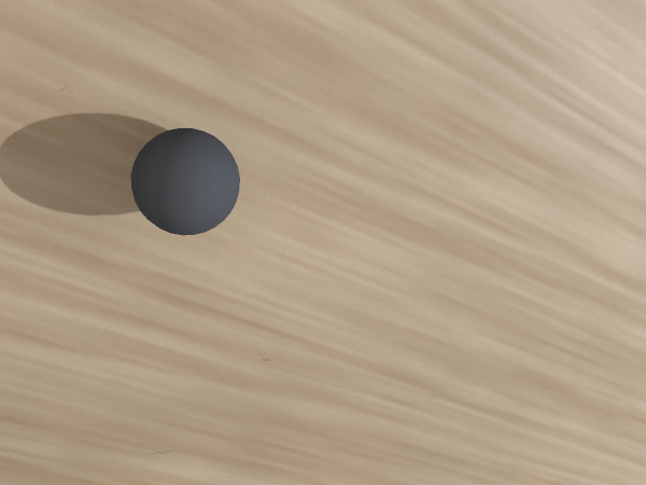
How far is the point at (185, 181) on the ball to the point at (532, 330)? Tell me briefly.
Close to 6 in.
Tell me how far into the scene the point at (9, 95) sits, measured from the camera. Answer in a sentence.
It's roughly 7 in from the lens.
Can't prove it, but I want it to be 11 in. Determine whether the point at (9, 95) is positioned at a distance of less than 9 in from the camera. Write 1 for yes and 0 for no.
1
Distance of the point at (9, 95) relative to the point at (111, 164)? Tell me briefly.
Around 1 in.
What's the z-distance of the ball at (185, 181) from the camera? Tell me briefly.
7 in or so.
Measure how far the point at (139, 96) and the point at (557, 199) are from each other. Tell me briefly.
About 5 in, straight-line.
